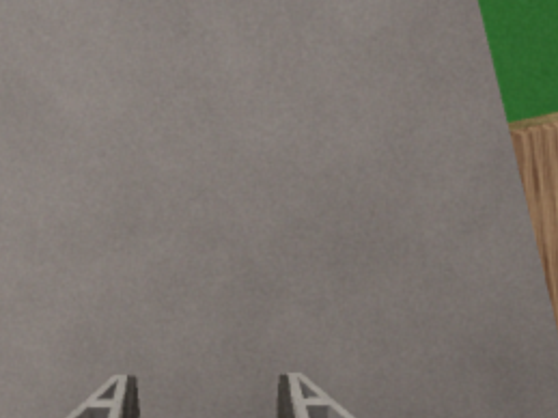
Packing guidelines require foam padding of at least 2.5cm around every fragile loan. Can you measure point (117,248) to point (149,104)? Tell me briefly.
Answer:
It's about 5.5cm.
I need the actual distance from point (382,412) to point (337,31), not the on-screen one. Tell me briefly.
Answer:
I'd say 14.7cm.
